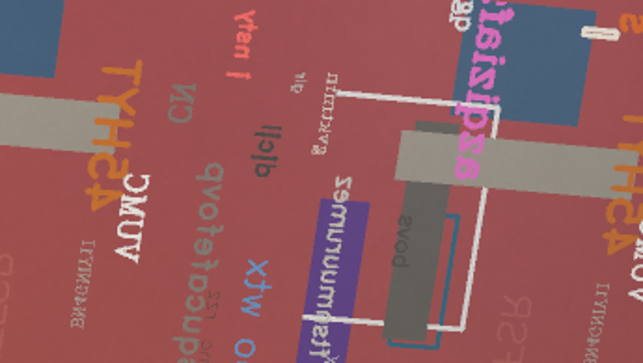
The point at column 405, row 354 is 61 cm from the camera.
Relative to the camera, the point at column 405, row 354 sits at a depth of 61 cm.
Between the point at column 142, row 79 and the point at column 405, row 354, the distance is 6.1 cm.
